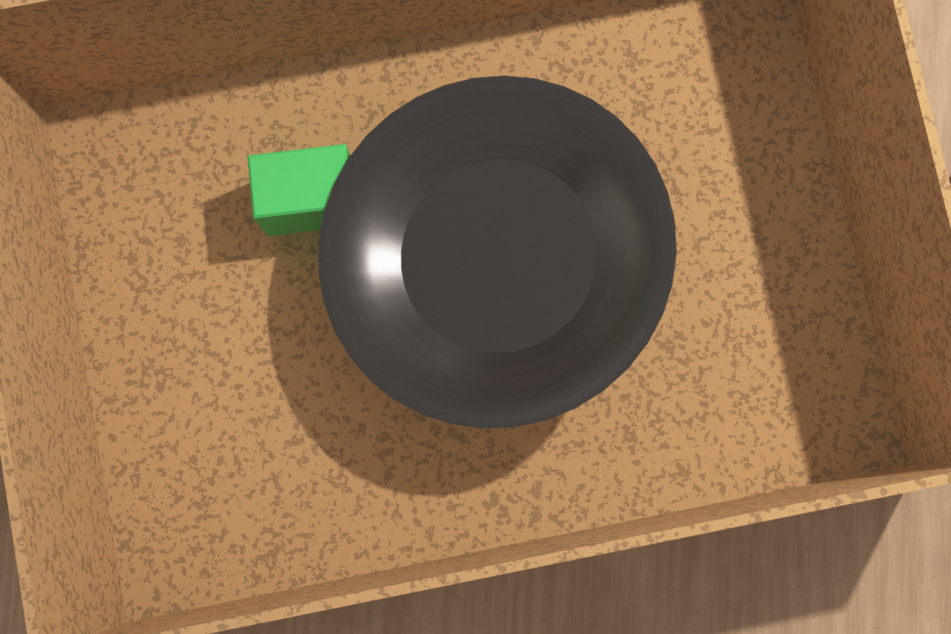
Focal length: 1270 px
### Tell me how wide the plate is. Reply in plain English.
I'd say 157 mm.

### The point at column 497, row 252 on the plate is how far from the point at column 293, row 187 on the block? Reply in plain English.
Approximately 96 mm.

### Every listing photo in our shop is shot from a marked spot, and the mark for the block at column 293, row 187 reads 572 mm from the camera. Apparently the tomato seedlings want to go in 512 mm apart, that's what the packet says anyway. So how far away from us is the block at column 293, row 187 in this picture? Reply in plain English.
You said it's 572 mm.

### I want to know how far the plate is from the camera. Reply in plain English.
It's 568 mm away.

